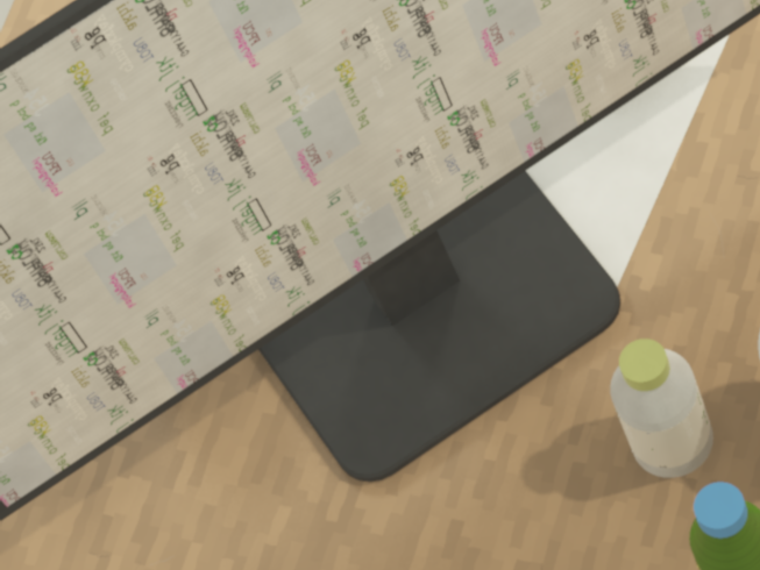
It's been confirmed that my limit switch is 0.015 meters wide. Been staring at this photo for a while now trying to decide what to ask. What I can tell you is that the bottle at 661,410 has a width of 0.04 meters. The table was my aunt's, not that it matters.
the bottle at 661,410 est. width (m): 0.04
